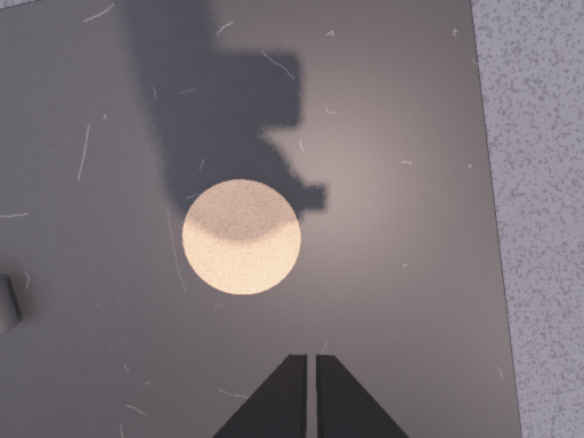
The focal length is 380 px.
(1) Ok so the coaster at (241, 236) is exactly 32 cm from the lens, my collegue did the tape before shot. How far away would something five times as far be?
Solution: 160 cm
